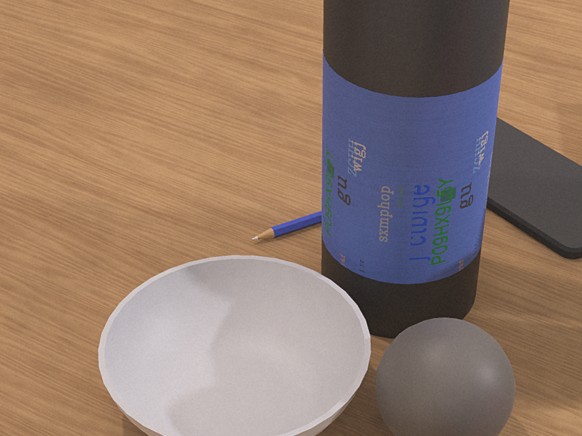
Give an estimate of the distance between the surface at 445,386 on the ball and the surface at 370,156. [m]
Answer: 0.117
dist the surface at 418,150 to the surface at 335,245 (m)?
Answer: 0.088
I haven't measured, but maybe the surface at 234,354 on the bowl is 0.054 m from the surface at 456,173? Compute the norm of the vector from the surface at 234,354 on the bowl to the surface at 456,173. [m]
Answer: 0.154
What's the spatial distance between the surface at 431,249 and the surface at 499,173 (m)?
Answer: 0.16
